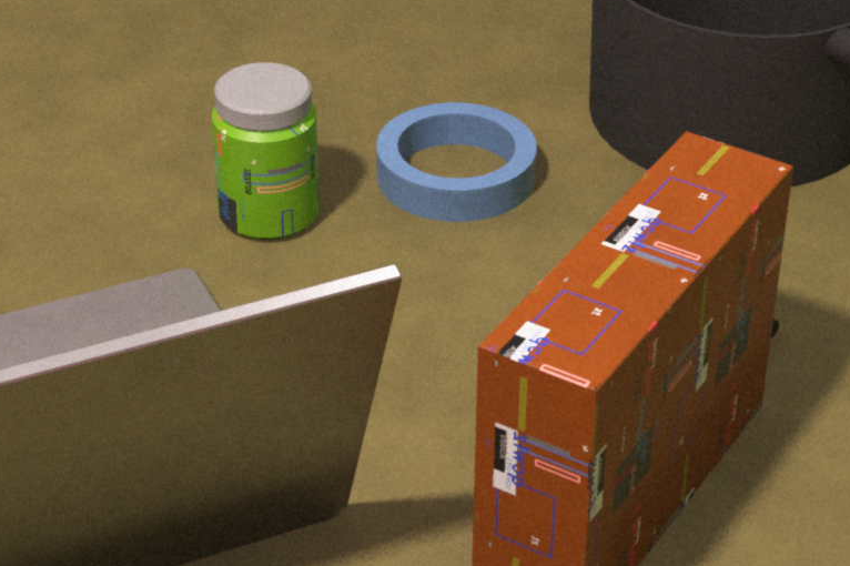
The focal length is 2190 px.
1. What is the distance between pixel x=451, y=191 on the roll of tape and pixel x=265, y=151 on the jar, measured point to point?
About 12.4 cm.
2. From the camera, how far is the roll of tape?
About 136.9 cm.
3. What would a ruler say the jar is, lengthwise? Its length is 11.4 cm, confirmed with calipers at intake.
11.4 cm.
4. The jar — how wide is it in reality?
About 6.5 cm.
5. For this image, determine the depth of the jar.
About 139.3 cm.
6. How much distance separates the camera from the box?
About 108.5 cm.
